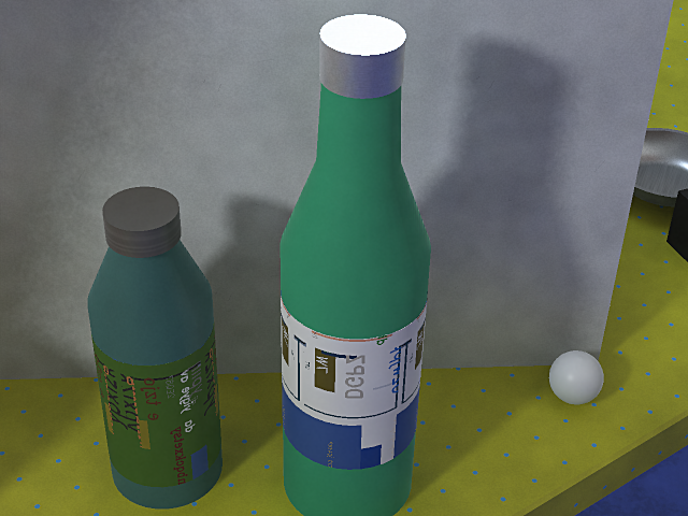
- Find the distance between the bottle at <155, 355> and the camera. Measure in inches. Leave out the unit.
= 19.1
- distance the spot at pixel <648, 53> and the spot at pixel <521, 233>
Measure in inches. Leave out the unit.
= 4.2
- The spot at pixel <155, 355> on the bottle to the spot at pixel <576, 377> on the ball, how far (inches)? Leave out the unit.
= 8.5
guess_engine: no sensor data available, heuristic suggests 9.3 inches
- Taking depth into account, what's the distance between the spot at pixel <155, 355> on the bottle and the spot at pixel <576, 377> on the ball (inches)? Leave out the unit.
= 8.5
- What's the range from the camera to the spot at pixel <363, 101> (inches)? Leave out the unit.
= 16.5
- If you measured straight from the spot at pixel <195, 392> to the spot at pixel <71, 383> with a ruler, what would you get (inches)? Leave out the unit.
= 4.8
